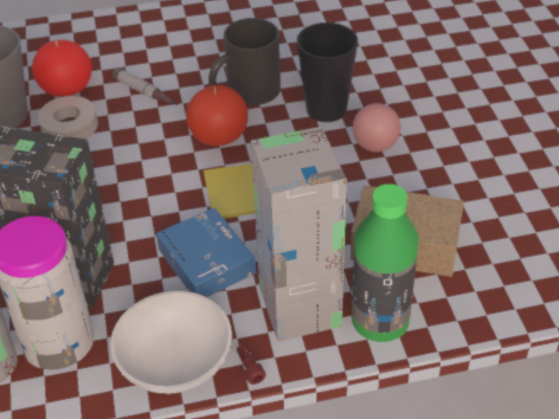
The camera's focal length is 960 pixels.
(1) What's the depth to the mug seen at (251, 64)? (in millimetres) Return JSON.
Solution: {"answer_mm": 1162}
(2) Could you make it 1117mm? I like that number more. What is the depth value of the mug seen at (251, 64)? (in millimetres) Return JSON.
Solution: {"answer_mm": 1162}
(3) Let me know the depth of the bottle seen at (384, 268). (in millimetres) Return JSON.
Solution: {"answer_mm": 870}
